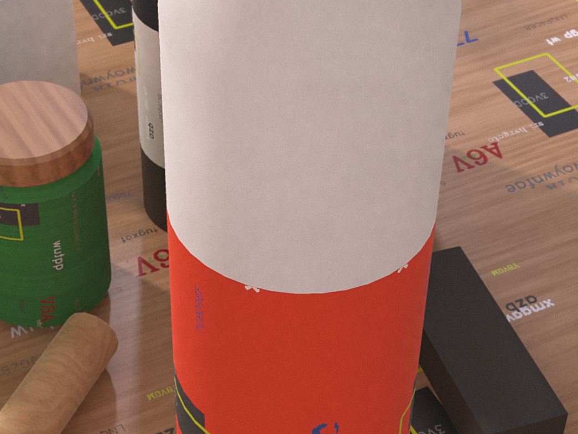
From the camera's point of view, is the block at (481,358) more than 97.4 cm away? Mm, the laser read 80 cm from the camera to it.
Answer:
no
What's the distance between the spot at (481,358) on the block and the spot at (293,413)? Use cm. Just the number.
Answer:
20.1
